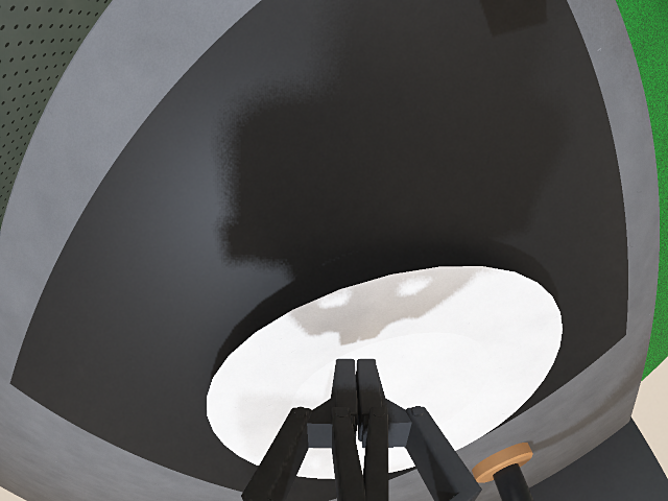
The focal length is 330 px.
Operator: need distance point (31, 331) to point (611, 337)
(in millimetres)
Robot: 475 mm.
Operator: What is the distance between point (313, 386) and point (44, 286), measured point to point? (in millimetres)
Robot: 168 mm.
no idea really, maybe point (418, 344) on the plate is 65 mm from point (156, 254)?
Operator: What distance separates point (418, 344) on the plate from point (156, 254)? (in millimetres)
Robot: 145 mm.
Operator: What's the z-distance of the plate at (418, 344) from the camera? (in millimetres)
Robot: 181 mm.
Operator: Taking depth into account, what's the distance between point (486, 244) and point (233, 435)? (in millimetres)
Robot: 200 mm.
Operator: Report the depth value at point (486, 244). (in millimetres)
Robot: 154 mm.
